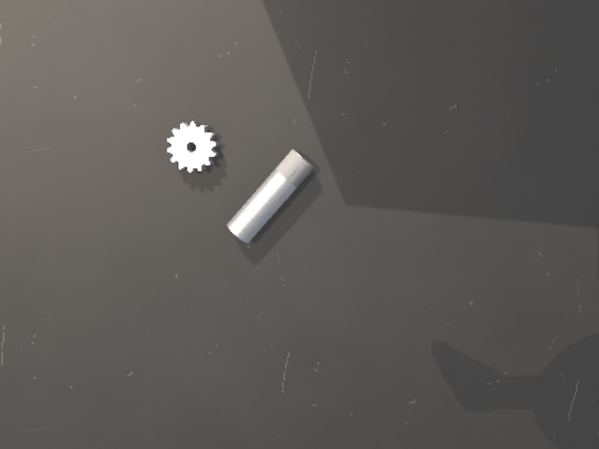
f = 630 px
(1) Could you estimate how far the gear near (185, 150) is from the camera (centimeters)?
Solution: Roughly 40 cm.
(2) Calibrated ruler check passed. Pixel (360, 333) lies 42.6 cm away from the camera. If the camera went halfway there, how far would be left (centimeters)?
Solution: 21.3 cm.
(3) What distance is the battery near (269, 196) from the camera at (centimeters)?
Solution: Roughly 39.7 cm.
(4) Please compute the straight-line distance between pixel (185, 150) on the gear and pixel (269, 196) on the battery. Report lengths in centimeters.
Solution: Roughly 6.1 cm.
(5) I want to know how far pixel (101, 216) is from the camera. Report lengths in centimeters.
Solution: Roughly 42 cm.
